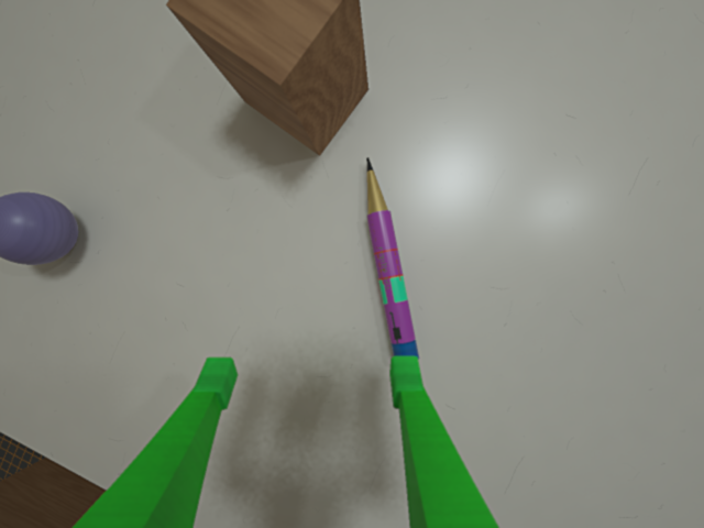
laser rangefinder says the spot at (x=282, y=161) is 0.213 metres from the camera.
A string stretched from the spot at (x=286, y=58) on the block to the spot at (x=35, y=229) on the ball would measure 0.174 metres.
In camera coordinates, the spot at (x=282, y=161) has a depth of 0.213 metres.
